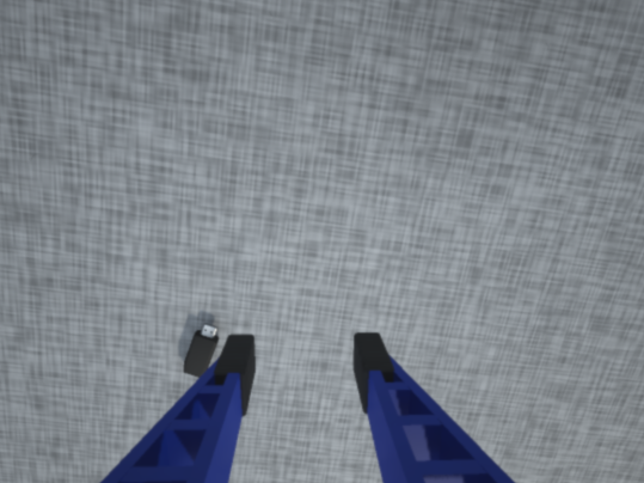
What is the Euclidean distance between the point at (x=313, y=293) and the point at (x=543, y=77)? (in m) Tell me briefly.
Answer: Straight line: 0.162 m.
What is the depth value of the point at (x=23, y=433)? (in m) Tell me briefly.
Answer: I'd say 0.219 m.
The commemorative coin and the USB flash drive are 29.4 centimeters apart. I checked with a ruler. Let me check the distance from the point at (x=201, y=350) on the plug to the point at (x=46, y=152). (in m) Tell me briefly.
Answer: They're about 0.131 m apart.
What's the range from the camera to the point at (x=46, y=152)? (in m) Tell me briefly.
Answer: Depth: 0.182 m.
